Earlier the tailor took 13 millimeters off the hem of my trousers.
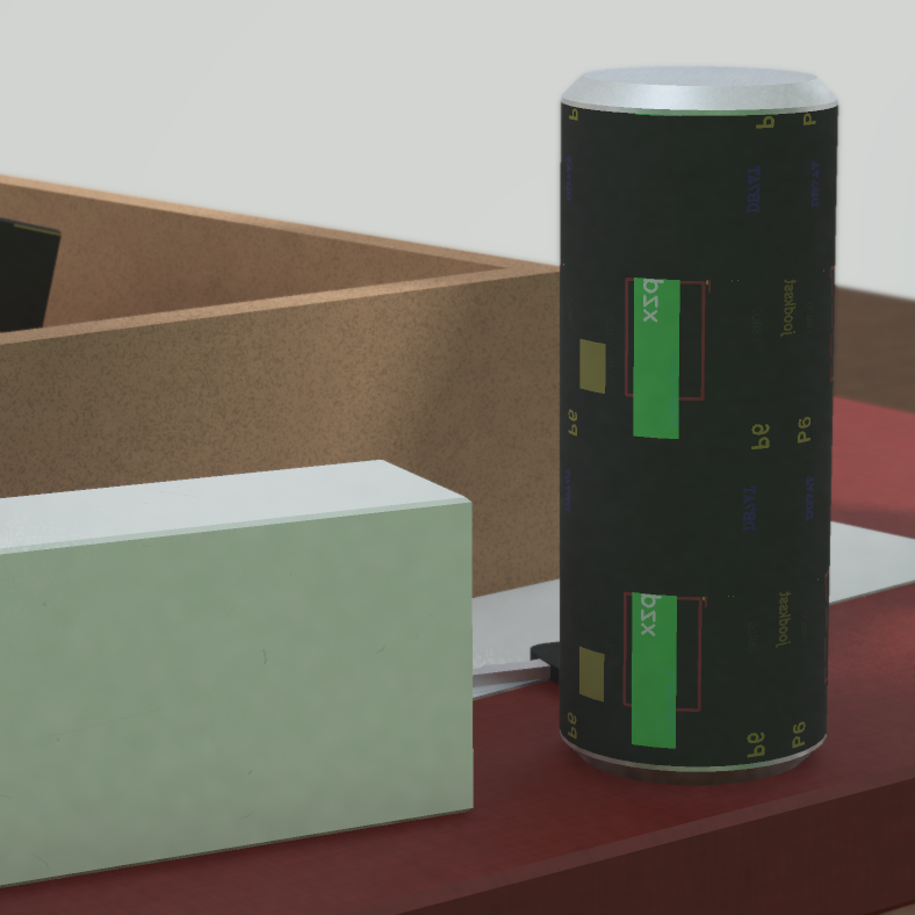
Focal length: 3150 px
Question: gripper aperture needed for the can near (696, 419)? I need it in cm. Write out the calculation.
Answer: Depth ≈ 60.2 cm
Opposite edges: (560, 424), (831, 424)
Size in the image = 831 - 560 = 271 px
Actual size = depth · size in the image / focal length = 60.2 · 271 / 3150 = 5.2 cm
